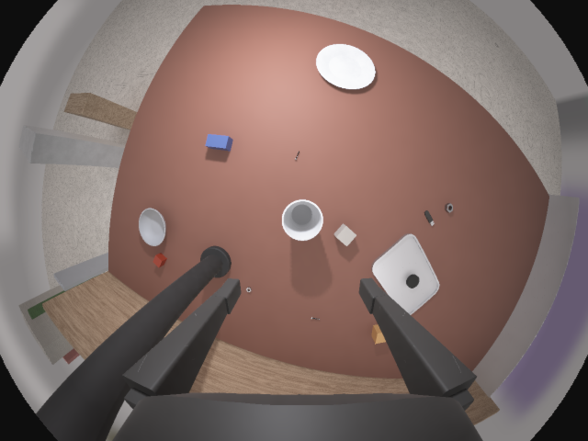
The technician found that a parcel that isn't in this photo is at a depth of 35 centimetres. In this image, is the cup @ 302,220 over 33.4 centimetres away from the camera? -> Yes.
